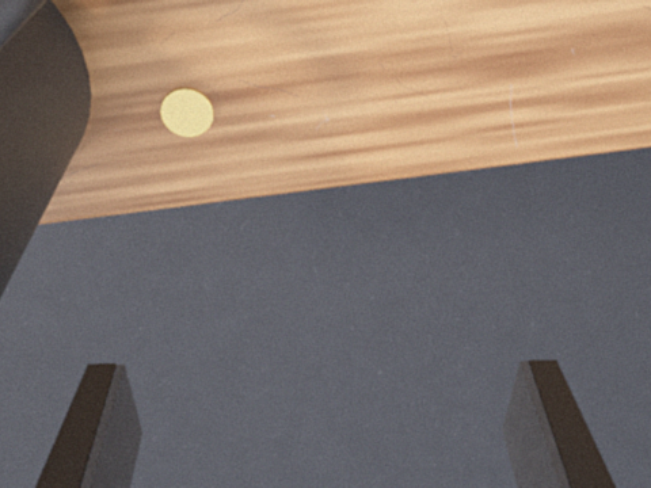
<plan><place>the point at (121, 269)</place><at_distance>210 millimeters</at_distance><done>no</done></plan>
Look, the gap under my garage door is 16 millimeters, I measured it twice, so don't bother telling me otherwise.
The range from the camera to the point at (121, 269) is 1132 millimeters.
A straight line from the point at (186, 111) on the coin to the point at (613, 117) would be 155 millimeters long.
